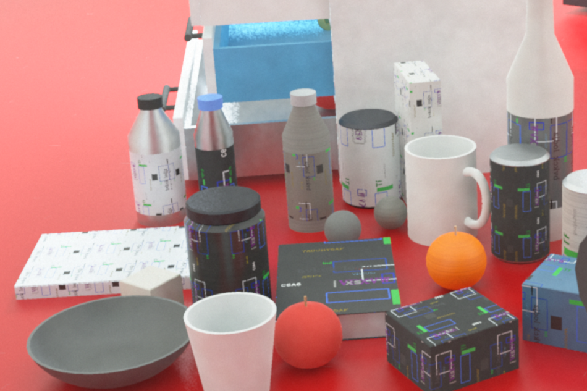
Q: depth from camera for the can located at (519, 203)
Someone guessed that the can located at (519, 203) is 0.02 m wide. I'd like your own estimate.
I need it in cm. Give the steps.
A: Real size ~ 6.4 cm
Opposite edges: (490, 203), (549, 203)
Size in pixels = 549 - 490 = 59 px
Focal length ~ 1270 px
Depth = focal length * real size / size in pixels = 1270 * 6.4 / 59 = 137.8 cm
